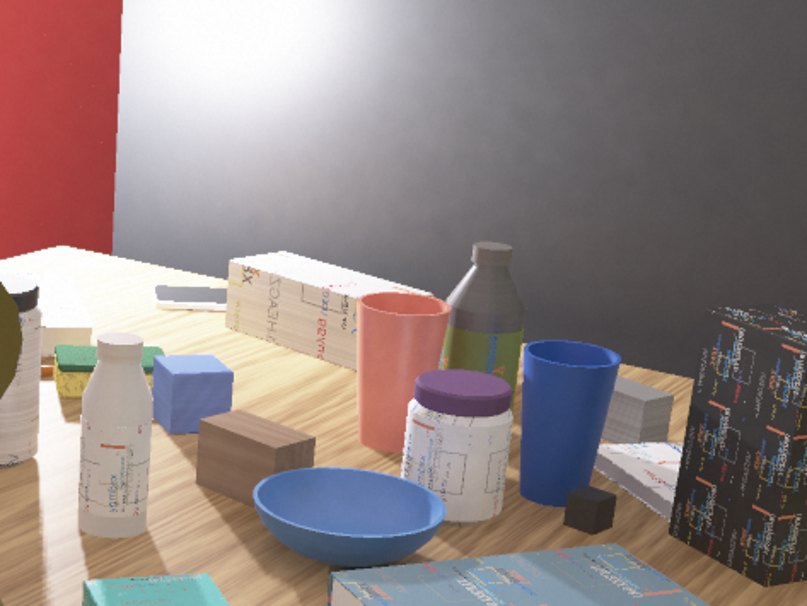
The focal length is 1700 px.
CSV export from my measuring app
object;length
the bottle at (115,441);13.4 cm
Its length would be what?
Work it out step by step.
True span ≈ 13.4 cm (given)
No estimate is needed, so the answer is 13.4 cm.
